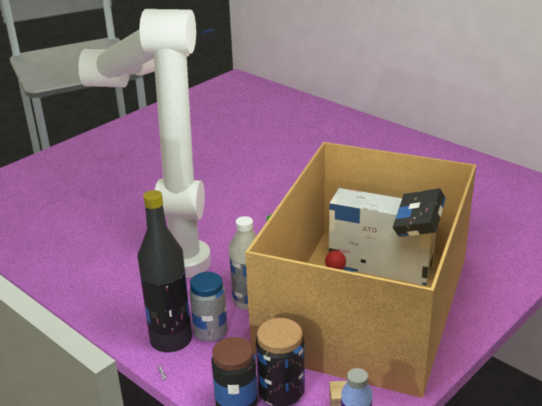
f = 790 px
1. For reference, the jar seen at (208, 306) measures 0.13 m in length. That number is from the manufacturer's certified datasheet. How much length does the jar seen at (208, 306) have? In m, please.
0.13
